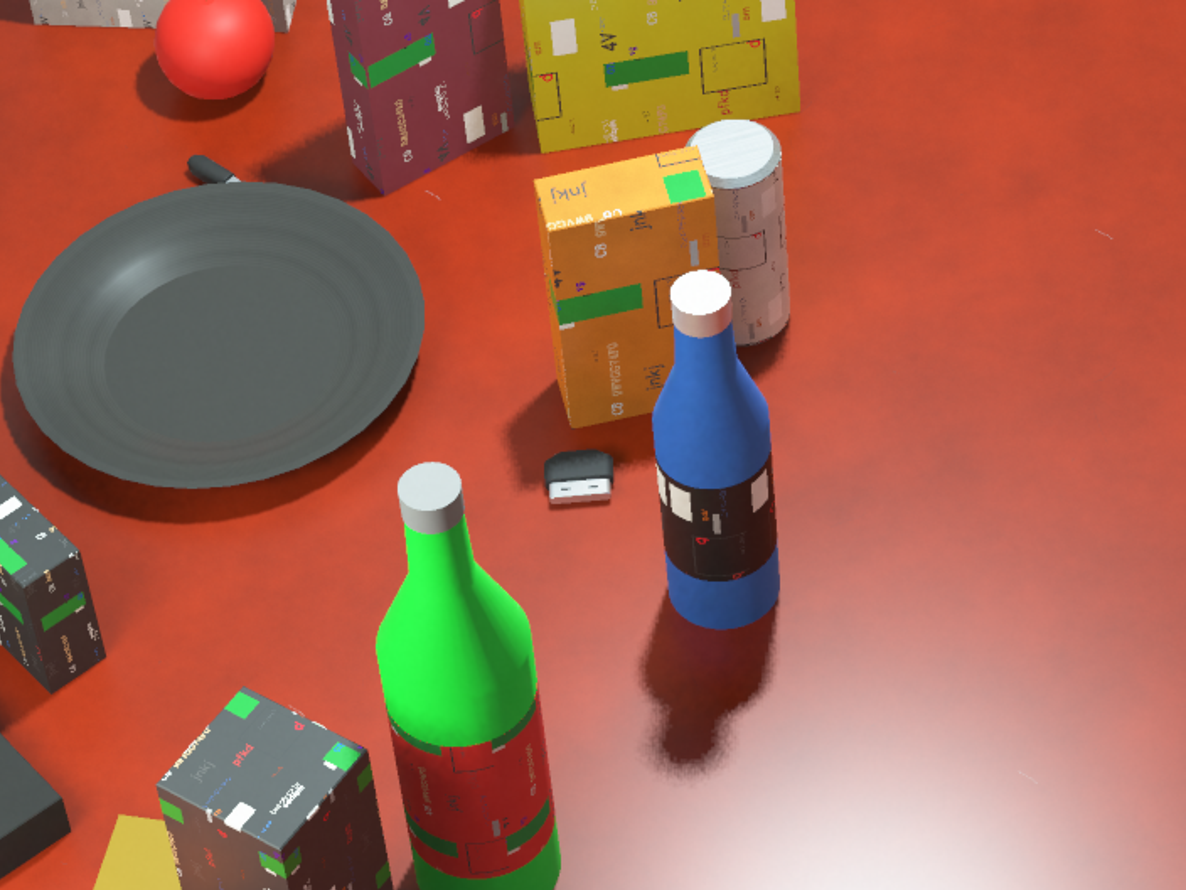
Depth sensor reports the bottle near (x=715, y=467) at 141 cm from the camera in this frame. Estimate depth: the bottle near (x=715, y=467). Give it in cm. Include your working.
Depth = 141.0 cm (from the question)
Answer: 141.0 cm
